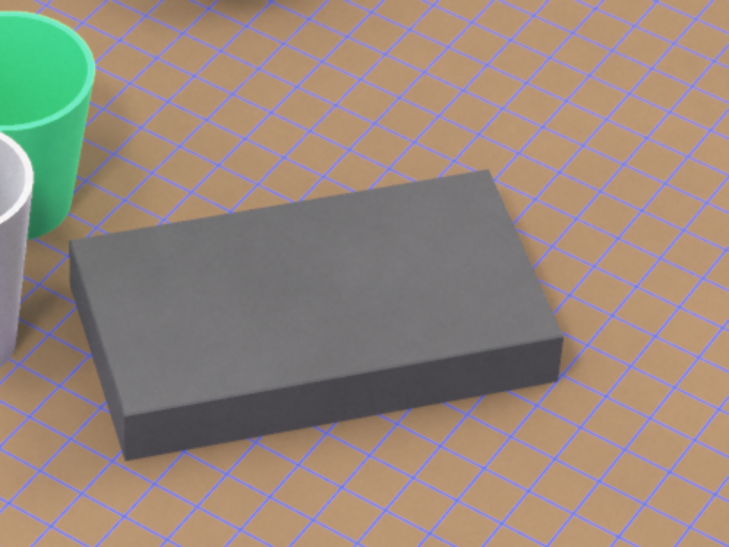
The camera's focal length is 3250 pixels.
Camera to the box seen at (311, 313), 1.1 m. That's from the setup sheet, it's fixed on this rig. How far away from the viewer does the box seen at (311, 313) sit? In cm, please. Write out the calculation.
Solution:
Distance from the camera ≈ 110.0 cm (given)
No estimate is needed, so the answer is 110.0 cm.
